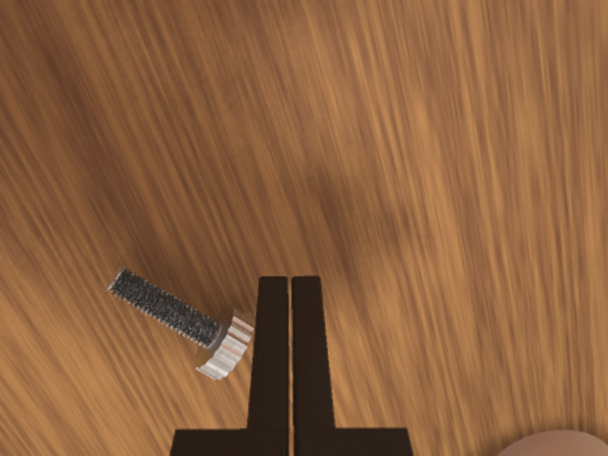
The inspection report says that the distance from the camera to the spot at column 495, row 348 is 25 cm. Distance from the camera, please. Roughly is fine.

25 cm

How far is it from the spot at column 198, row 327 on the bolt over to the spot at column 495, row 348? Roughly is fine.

13 cm

